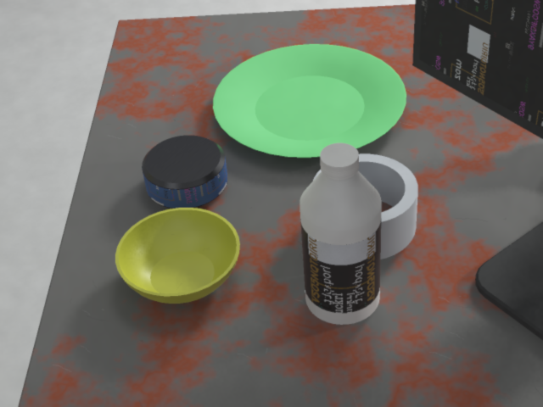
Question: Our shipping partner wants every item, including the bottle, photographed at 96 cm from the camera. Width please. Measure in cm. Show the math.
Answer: Depth: about 74.4 cm
Edge pixels: (301, 234), (380, 234)
Size in pixels = 380 - 301 = 79 px
Focal length: about 910 px
True size = depth * size in pixels / focal length = 74.4 * 79 / 910 = 6.5 cm
